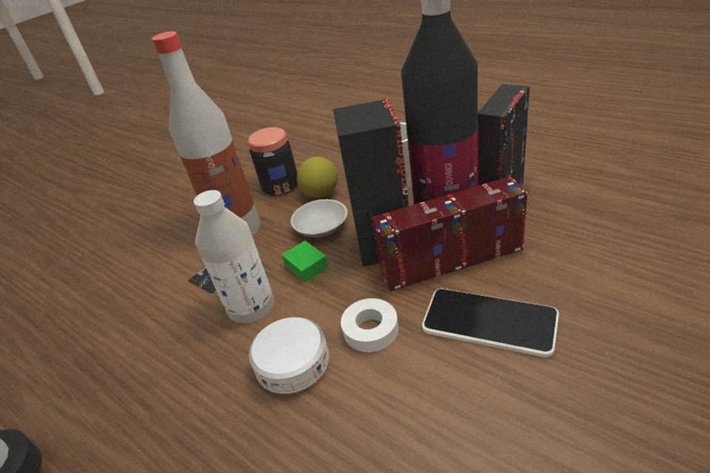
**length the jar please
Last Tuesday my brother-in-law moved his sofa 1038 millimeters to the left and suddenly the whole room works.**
~111 millimeters

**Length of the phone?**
~141 millimeters

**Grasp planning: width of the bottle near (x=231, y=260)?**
~61 millimeters

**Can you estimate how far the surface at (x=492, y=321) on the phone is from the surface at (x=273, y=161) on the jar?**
~433 millimeters

